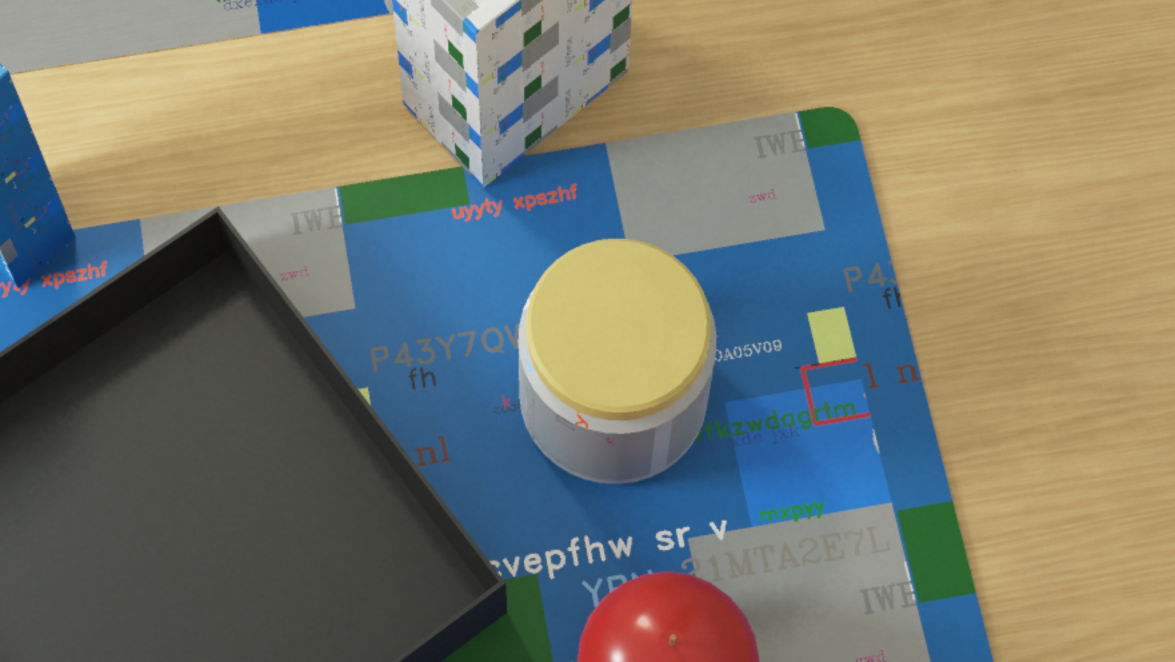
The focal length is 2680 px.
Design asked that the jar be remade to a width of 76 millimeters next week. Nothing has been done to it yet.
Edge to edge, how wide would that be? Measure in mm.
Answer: 86
